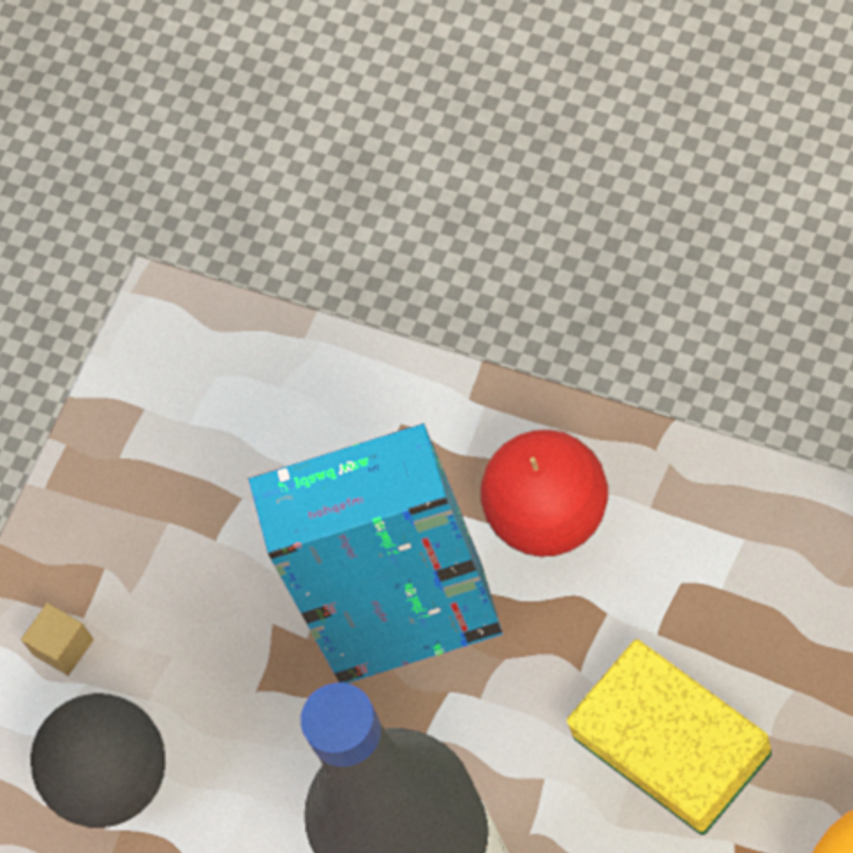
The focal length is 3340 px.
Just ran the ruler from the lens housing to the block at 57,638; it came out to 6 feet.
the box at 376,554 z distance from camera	6 feet
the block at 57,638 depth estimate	6 feet
